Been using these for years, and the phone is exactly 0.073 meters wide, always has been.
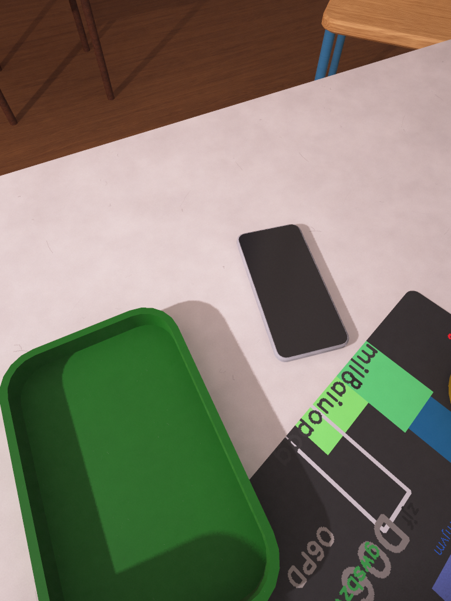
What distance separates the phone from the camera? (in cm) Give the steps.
True size: about 7.3 cm, as given
Edge pixels: (256, 303), (323, 280)
Apparent size = sqrt((323 - 256)^2 + (303 - 280)^2) = 71 px
Focal length: about 380 px
Depth = focal length * true size / apparent size = 380 * 7.3 / 71 = 39.1 cm
